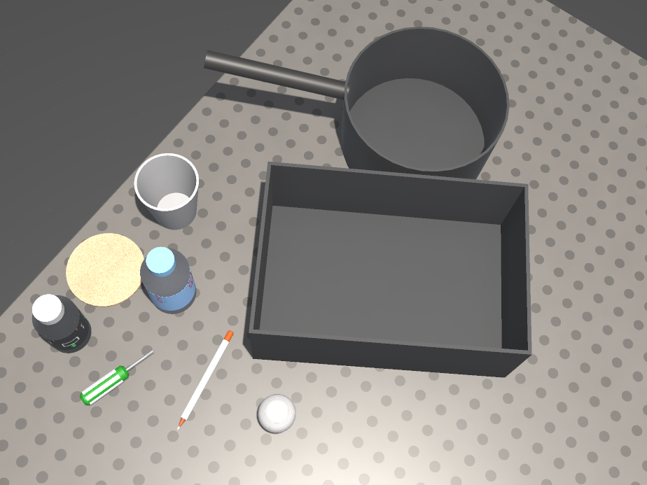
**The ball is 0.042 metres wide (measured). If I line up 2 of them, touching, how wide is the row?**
It works out to 0.084 metres.

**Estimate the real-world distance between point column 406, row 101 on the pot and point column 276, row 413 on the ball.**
I get 0.456 metres.

